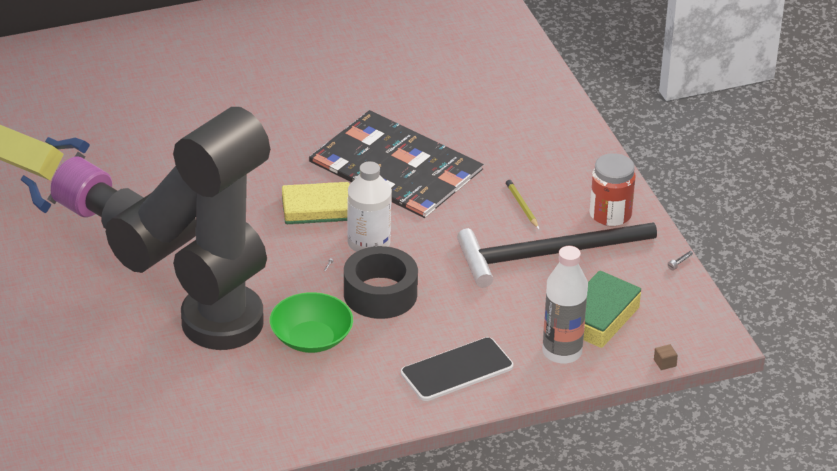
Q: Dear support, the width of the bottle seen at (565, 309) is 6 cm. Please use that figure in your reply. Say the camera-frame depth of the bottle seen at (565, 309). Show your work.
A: Actual size = 6.0 cm, as given
Edge pixels: (545, 303), (585, 306)
Size in pixels = sqrt((585 - 545)^2 + (306 - 303)^2) = 40 px
Focal length: about 2600 px
Depth = focal length * actual size / size in pixels = 2600 * 6.0 / 40 = 390.0 cm
